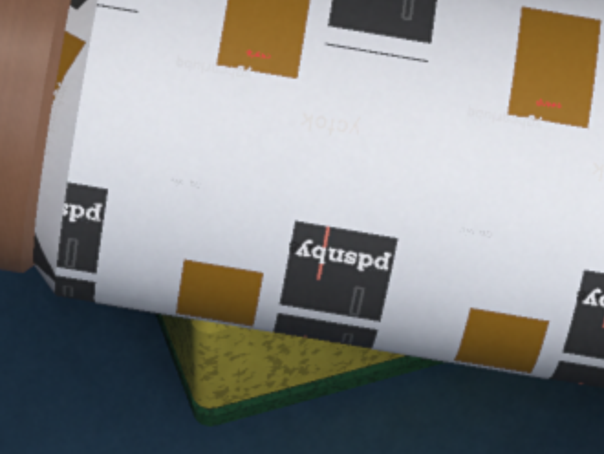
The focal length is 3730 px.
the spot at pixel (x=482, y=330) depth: 692 millimetres
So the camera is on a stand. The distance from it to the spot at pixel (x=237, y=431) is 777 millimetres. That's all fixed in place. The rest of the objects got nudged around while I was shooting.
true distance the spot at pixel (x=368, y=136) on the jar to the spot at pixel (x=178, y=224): 39 millimetres
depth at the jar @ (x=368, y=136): 674 millimetres
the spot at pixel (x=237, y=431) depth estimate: 777 millimetres
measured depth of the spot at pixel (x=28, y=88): 676 millimetres
